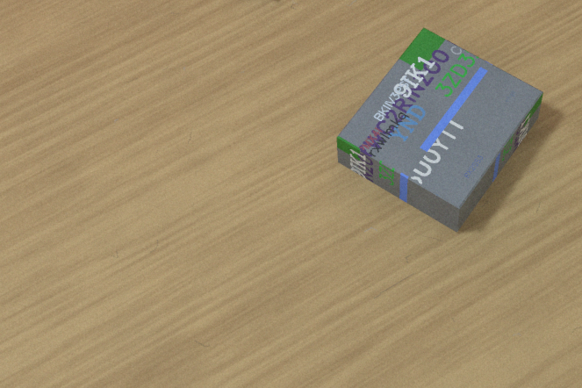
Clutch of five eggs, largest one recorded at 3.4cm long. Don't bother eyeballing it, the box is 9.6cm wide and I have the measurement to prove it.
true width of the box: 9.6cm
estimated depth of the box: 84.4cm
